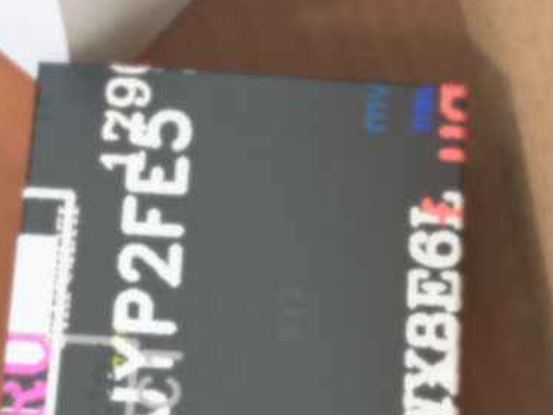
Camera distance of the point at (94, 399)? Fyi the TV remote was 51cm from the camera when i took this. 29.3cm
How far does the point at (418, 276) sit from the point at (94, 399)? 5.3cm
